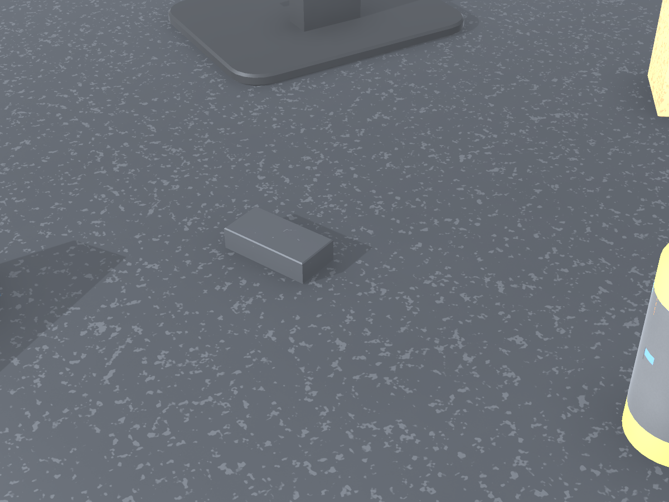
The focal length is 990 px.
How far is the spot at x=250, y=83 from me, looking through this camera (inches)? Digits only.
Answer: 30.2
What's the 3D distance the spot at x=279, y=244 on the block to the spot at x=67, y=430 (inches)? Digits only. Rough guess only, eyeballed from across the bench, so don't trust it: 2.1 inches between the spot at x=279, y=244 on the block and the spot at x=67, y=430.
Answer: 6.5
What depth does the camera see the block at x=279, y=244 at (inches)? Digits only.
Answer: 22.7
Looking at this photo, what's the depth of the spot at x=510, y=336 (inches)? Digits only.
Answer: 21
